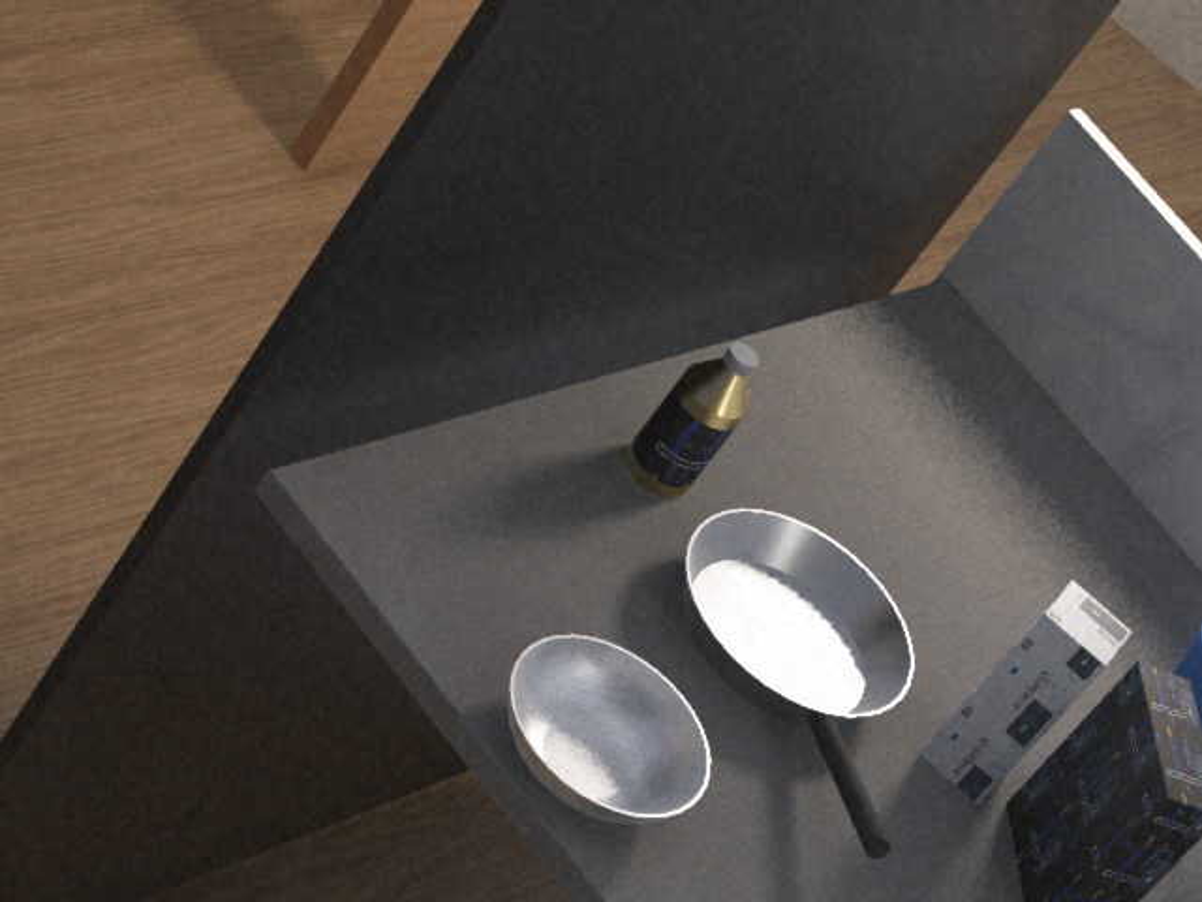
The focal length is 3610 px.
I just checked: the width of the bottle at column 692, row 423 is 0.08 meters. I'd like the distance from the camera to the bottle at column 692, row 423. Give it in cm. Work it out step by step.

Real size = 8.0 cm (as stated)
Edge pixels: (667, 394), (726, 440)
Size in pixels = √((726 − 667)² + (440 − 394)²) = 75 px
Depth = focal length × real size / size in pixels = 3610 × 8.0 / 75 = 385.1 cm
